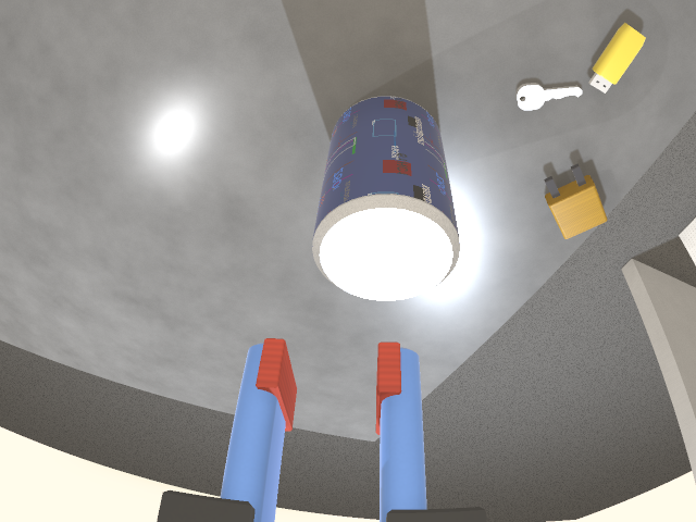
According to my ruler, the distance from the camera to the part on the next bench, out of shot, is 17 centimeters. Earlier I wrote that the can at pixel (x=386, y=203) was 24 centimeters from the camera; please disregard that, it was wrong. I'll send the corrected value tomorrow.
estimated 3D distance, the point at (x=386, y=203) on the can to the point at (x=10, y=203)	39 centimeters
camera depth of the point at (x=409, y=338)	46 centimeters
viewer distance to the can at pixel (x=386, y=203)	20 centimeters
